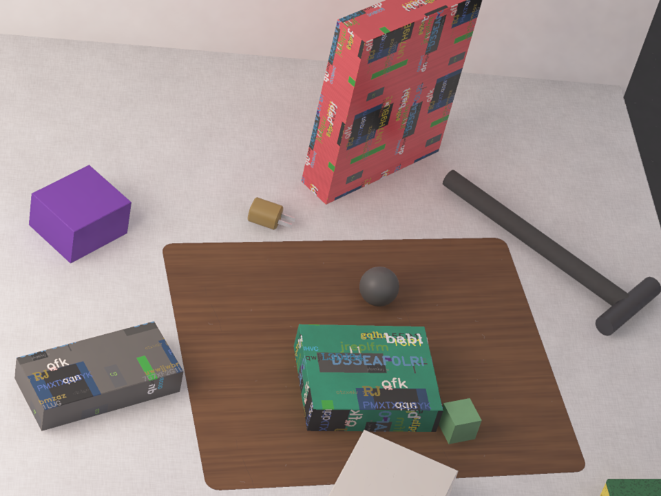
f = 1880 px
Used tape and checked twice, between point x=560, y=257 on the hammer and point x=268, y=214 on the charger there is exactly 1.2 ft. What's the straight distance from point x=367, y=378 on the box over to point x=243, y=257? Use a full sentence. The straight-line distance between point x=367, y=378 on the box and point x=243, y=257 is 0.8 ft.
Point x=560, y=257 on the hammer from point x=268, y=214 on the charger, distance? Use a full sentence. The segment joining point x=560, y=257 on the hammer and point x=268, y=214 on the charger has a length of 1.2 ft.
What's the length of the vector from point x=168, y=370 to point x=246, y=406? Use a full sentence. The segment joining point x=168, y=370 and point x=246, y=406 has a length of 0.3 ft.
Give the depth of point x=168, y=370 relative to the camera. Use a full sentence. Point x=168, y=370 is at a depth of 6.8 ft.
